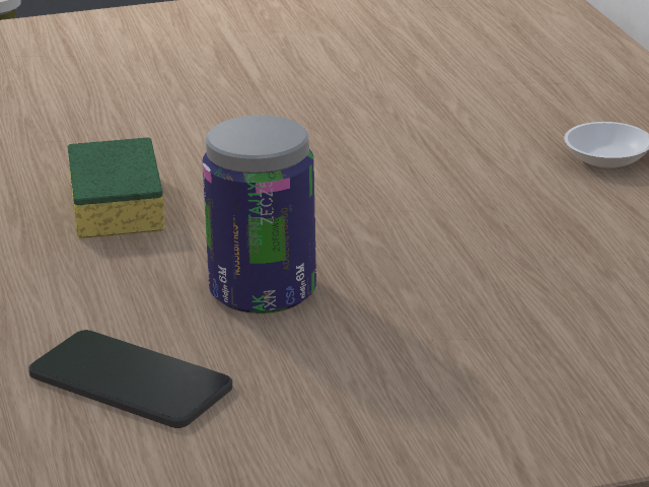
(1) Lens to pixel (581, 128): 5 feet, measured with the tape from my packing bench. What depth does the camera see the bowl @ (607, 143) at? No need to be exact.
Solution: 5 feet
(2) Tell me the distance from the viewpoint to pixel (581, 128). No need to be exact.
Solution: 5 feet
